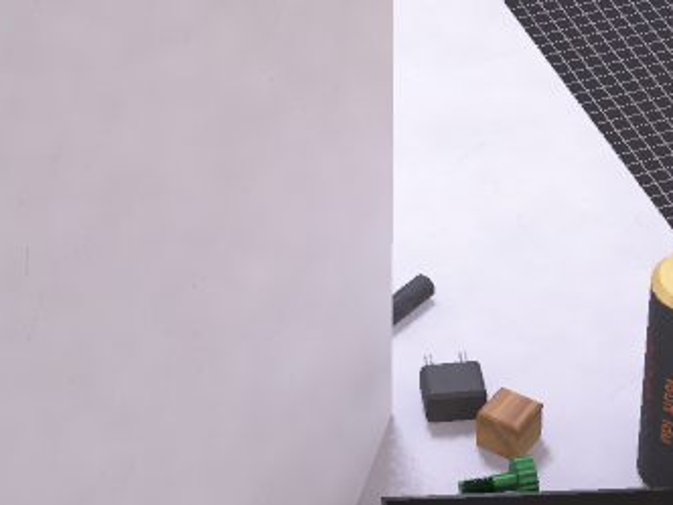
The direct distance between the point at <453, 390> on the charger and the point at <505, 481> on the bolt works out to 0.07 meters.
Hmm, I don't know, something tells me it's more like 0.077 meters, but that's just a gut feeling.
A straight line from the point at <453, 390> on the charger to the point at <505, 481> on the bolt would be 0.07 meters long.
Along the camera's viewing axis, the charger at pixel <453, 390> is 1.496 meters out.
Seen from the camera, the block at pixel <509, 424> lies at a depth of 1.469 meters.
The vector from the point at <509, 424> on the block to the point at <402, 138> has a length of 0.289 meters.
